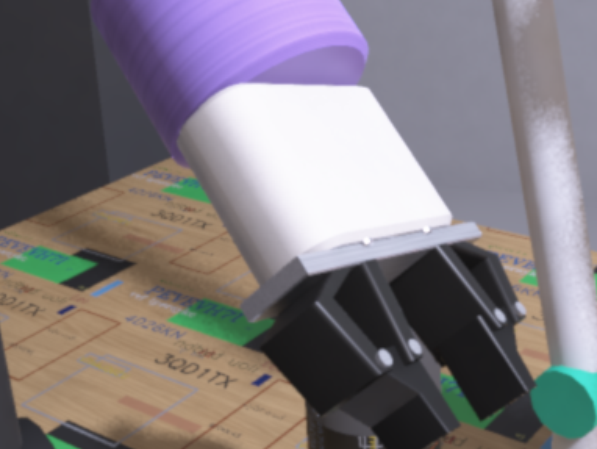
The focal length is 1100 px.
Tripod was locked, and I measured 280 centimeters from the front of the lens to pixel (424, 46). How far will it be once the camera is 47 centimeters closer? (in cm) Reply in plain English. Going by the figure you gave, it's 233 centimeters.
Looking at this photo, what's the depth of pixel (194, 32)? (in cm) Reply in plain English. The depth of pixel (194, 32) is 24.7 centimeters.
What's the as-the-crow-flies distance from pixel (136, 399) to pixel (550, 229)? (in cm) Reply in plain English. Measured in 3D, the distance from pixel (136, 399) to pixel (550, 229) is 35.6 centimeters.
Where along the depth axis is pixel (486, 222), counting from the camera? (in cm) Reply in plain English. The camera sees pixel (486, 222) at a depth of 269.7 centimeters.
